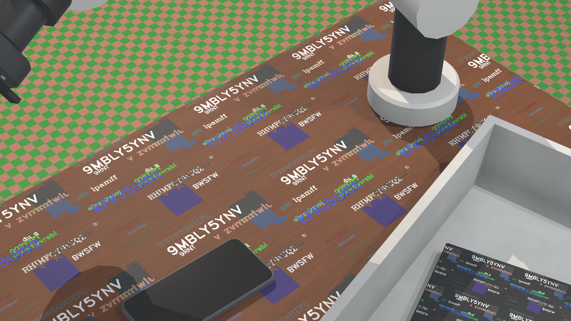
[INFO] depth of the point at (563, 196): 43.2 inches
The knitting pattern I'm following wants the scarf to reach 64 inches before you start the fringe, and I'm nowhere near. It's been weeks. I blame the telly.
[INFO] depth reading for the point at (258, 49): 90 inches
